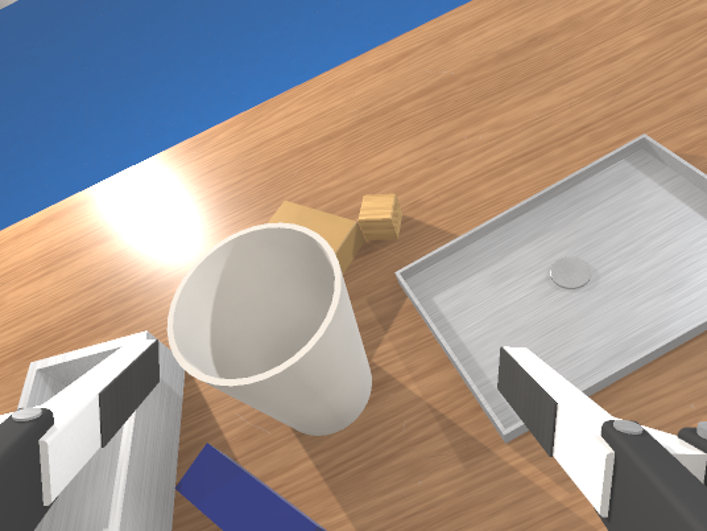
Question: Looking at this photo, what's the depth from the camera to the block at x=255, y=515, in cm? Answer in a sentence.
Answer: The range from the camera to the block at x=255, y=515 is 25.9 cm.

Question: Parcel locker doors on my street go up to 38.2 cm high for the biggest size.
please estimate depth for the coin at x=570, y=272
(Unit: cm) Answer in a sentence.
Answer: The coin at x=570, y=272 is at a depth of 31.3 cm.

